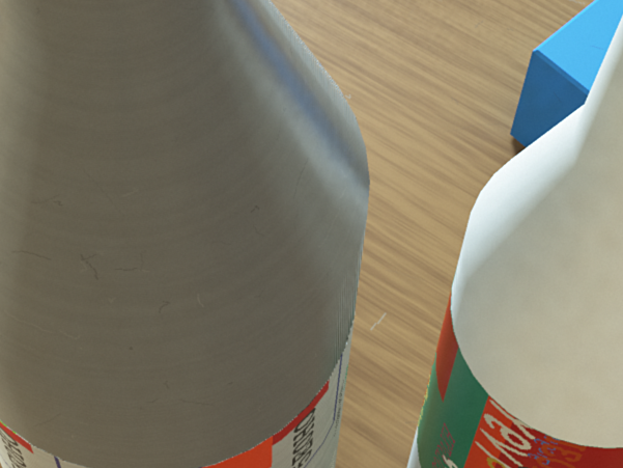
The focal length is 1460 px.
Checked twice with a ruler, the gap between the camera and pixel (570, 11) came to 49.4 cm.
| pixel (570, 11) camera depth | 49.4 cm. |
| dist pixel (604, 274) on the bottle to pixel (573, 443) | 5.1 cm. |
